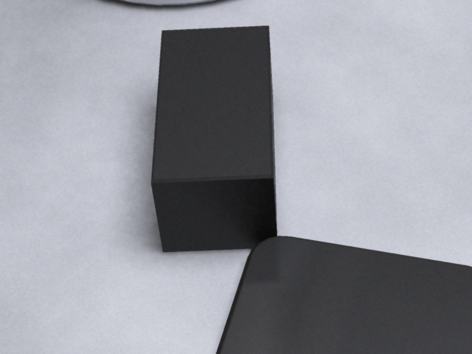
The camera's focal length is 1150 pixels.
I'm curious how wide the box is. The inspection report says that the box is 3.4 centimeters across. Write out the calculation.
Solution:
Actual size = 3.4 cm (your figure)
So the width is 3.4 cm.
